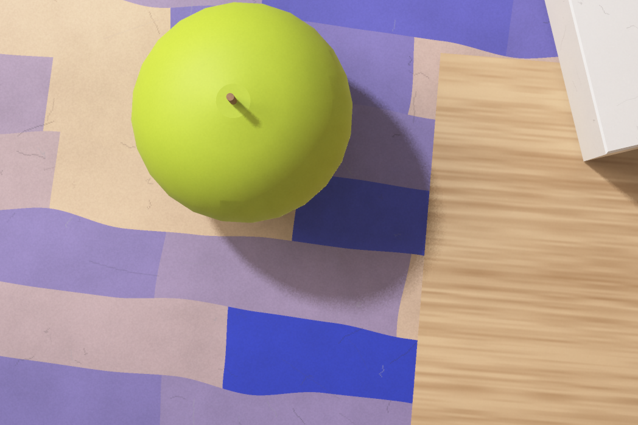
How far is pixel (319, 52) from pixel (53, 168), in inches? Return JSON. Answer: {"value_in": 5}
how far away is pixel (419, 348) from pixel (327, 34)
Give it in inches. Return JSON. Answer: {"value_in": 5.1}
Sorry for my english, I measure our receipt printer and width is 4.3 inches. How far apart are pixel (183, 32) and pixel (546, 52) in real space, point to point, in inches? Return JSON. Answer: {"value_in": 5.9}
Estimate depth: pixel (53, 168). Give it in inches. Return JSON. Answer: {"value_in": 17.2}
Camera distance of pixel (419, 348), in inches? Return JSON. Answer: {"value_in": 17}
